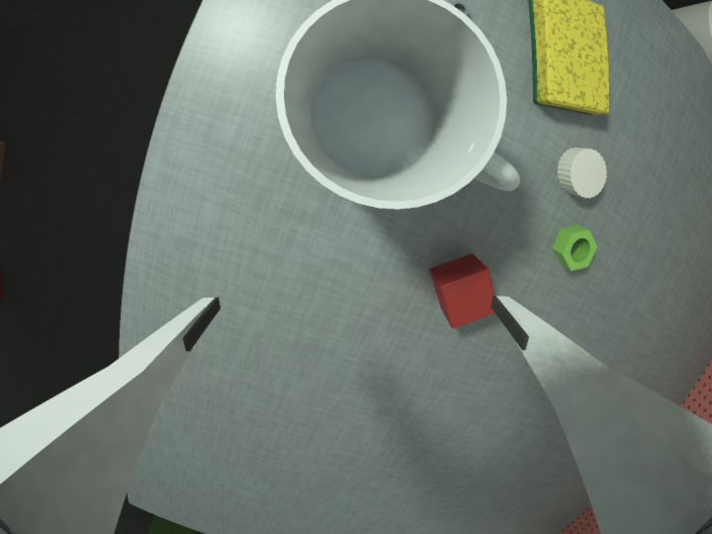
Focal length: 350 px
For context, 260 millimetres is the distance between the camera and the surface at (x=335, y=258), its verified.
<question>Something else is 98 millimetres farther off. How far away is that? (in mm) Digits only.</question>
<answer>358</answer>
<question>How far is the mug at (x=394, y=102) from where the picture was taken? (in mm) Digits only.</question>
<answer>219</answer>
